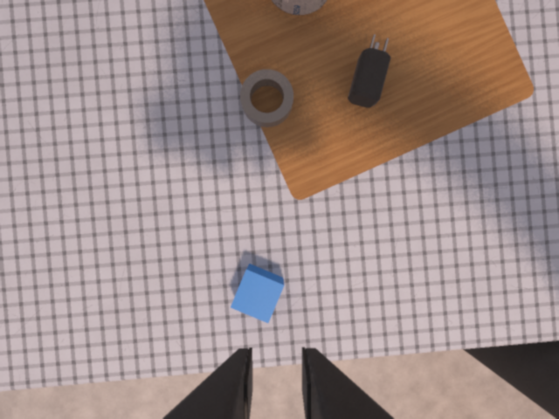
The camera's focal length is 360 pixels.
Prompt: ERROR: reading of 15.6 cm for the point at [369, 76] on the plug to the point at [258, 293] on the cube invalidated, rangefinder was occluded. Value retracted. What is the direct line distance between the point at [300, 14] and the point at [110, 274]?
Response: 31.6 cm

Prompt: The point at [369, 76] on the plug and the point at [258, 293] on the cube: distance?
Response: 22 cm

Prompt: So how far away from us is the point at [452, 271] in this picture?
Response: 36.3 cm

